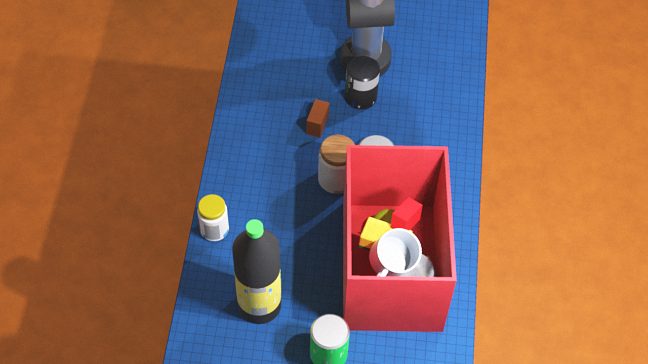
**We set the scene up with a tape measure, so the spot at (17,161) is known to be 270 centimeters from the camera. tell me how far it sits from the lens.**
270 centimeters

